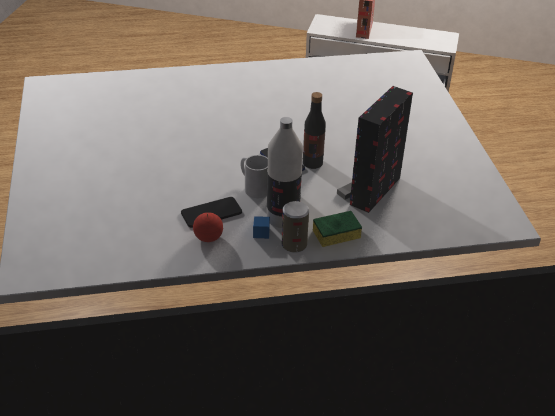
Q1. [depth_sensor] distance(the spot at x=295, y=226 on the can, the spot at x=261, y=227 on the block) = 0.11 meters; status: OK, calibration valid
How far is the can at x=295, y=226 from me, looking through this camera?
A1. 1.93 meters

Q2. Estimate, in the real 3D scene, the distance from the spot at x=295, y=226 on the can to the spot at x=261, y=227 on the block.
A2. 0.11 meters

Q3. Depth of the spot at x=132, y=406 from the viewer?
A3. 1.66 meters

